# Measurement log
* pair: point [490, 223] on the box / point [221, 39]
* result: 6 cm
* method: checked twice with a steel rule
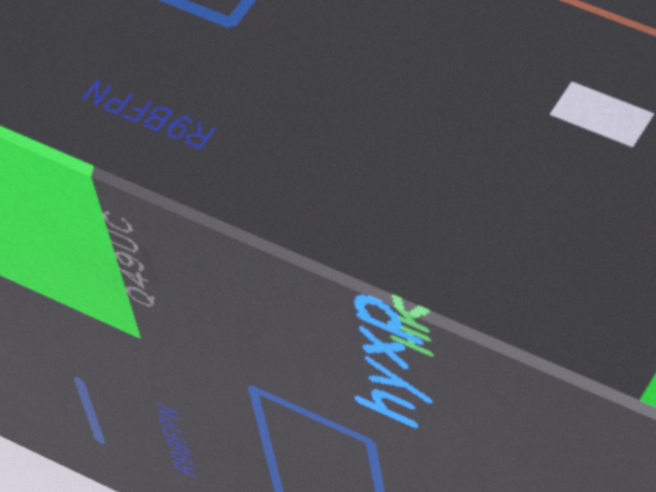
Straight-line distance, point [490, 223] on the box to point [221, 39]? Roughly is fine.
6 cm

